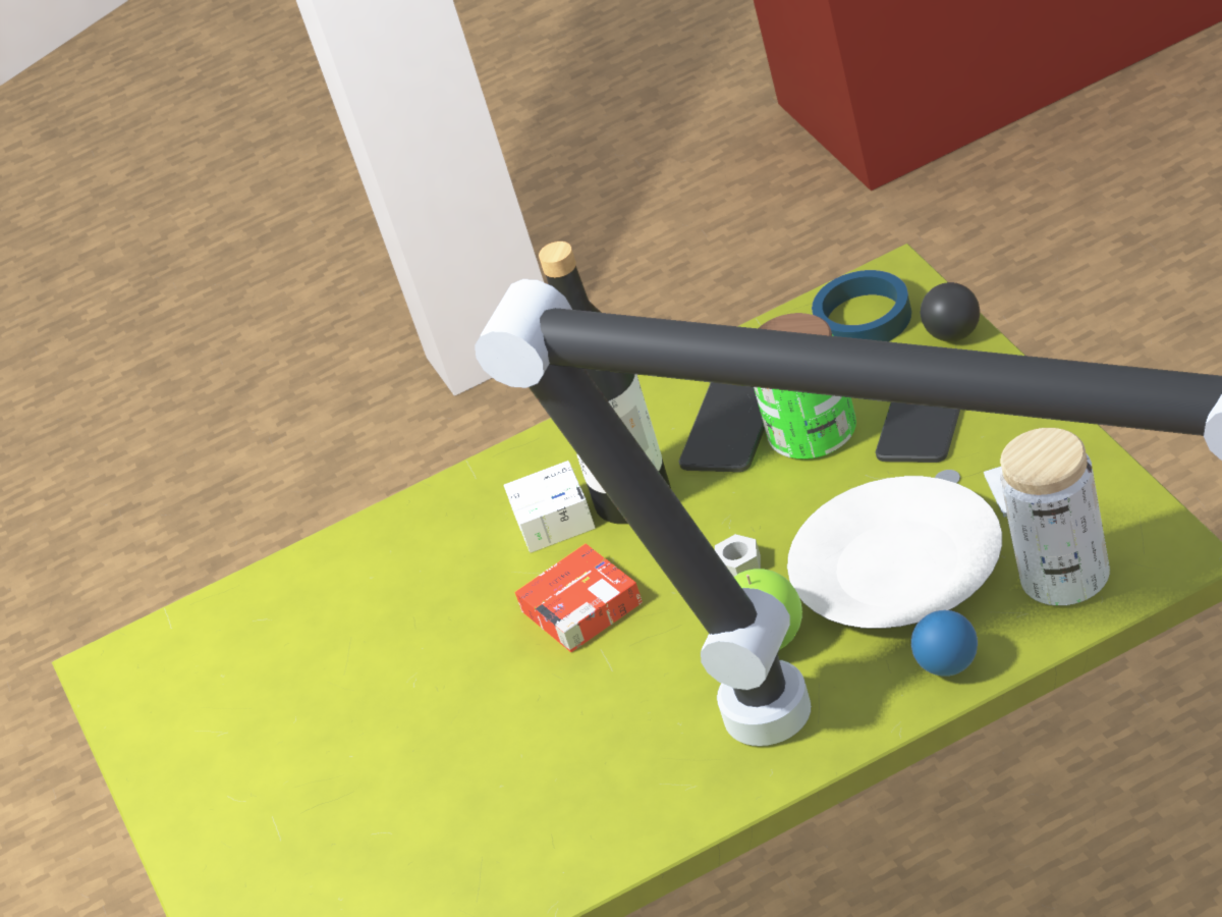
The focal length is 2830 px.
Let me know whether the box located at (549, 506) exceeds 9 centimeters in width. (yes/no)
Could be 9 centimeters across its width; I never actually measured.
no

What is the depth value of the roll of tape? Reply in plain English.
Close to 285 centimeters.

